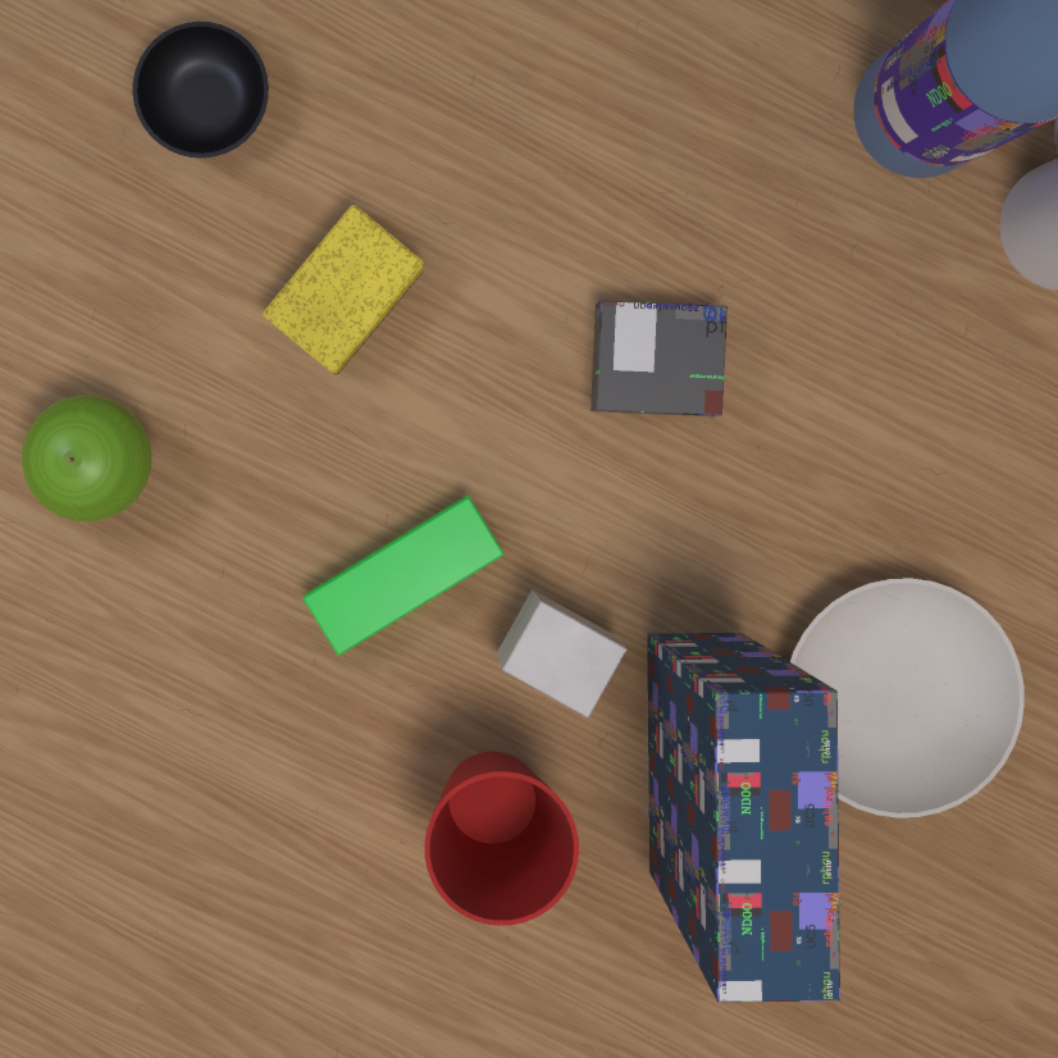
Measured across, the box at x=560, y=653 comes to 2.7 in.
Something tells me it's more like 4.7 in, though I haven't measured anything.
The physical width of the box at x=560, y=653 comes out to 2.7 in.
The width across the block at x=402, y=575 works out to 1.7 in.
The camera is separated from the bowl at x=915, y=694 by 34.8 in.
